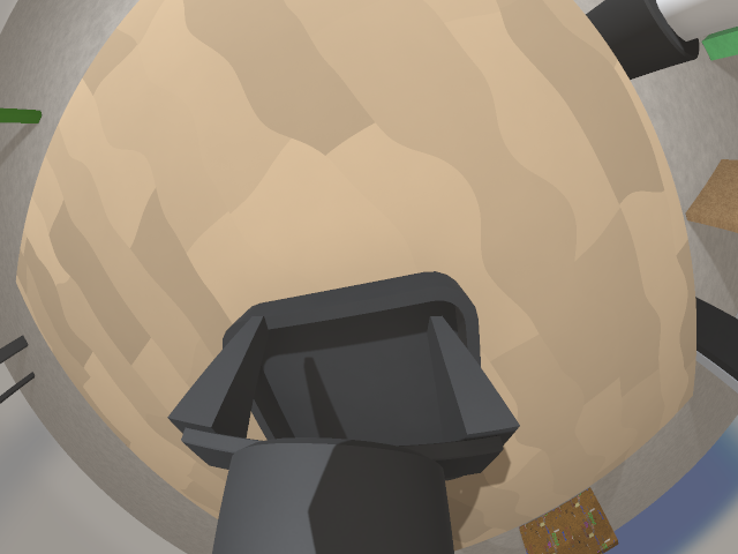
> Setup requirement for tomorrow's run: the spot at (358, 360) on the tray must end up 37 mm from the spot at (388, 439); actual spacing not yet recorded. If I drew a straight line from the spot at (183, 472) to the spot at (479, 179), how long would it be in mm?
431 mm
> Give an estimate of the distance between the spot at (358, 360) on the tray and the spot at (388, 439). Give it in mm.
79 mm
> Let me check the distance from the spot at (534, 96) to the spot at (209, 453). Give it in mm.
236 mm
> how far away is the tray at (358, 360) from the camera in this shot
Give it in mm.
185 mm
